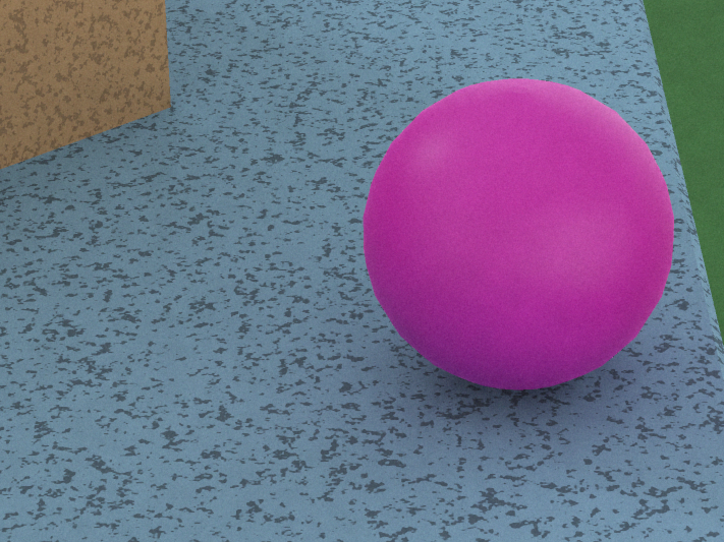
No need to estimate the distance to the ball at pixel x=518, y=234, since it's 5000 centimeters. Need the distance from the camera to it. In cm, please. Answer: It looks closer to 44.1 centimeters, so I'd double-check that 5000 centimeters.
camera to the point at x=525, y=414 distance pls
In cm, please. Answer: 46.7 centimeters.
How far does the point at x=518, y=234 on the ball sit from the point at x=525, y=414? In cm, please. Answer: 4.2 centimeters.
